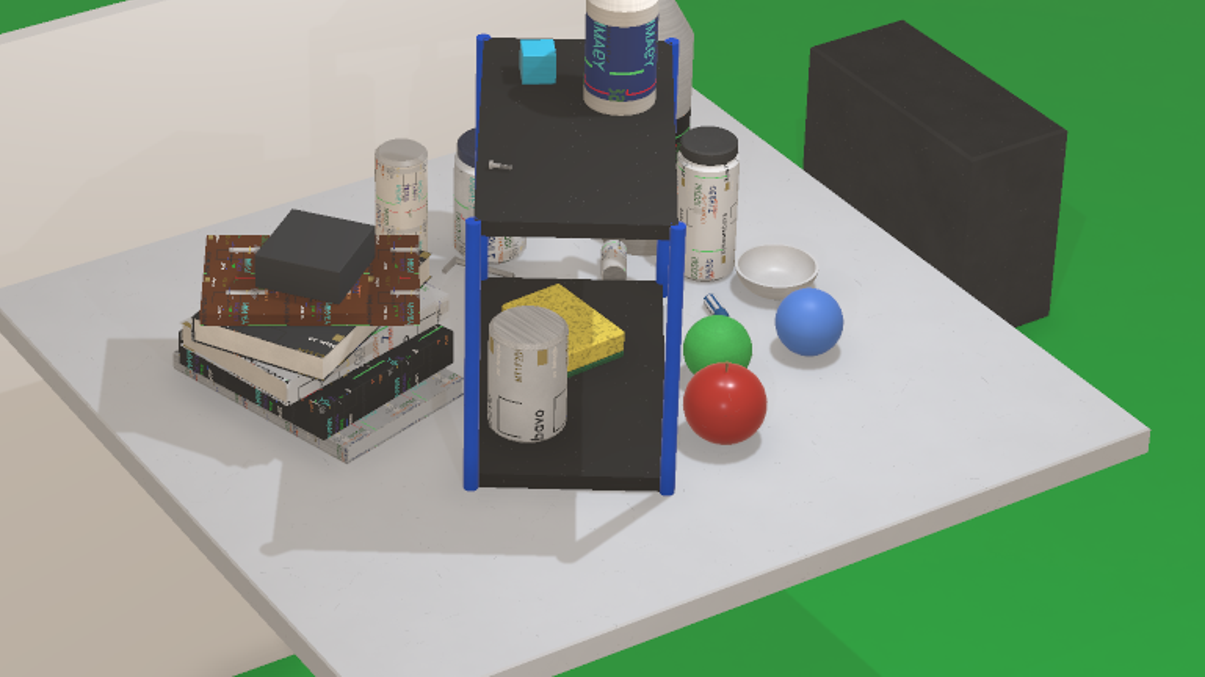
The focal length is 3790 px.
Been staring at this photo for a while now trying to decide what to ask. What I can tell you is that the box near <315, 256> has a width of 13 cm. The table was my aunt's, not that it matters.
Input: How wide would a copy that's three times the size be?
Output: Going by the figure you gave, it's 39 cm.
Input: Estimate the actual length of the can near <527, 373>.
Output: 16 cm end to end.
